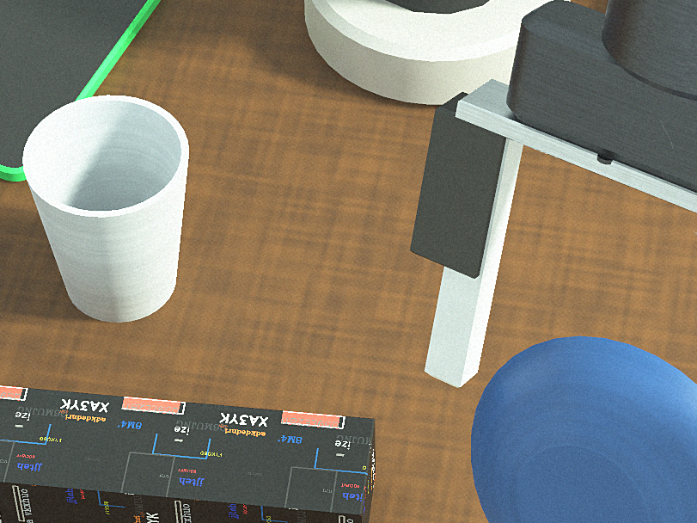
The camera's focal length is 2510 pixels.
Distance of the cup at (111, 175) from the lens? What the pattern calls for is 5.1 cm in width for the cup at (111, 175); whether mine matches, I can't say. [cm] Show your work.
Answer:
Actual size: about 6.0 cm
Opposite edges: (45, 232), (186, 181)
Apparent size = sqrt((186 - 45)^2 + (232 - 181)^2) = 150 px
Depth = focal length * actual size / apparent size = 2510 * 6.0 / 150 = 100.4 cm
